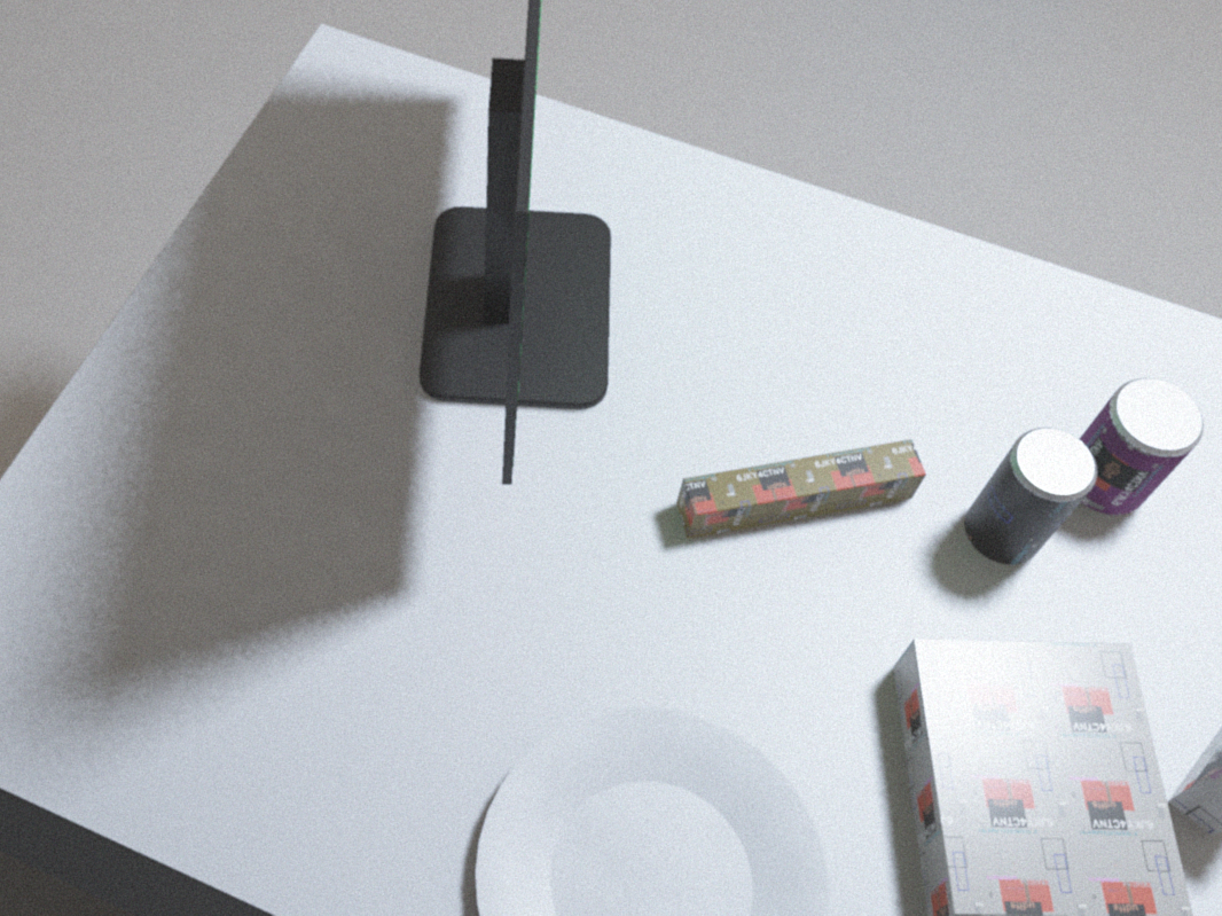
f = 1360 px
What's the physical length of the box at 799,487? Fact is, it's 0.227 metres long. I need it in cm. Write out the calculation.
Real size ≈ 22.7 cm (given)
No estimate is needed, so the answer is 22.7 cm.
